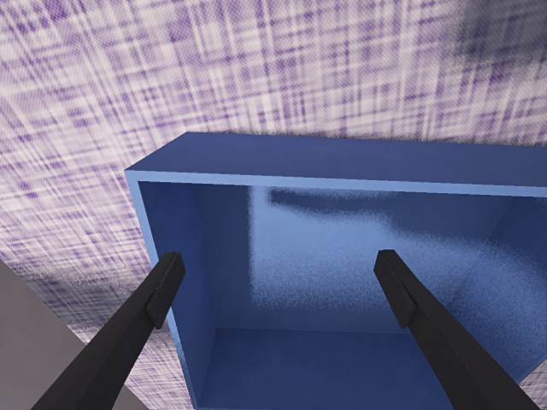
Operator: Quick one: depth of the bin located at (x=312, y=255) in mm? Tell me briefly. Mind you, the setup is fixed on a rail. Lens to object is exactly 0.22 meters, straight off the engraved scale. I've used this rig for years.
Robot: The camera sees the bin located at (x=312, y=255) at a depth of 220 mm.
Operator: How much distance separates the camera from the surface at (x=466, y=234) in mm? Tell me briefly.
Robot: Seen from the camera, the surface at (x=466, y=234) lies at a depth of 206 mm.
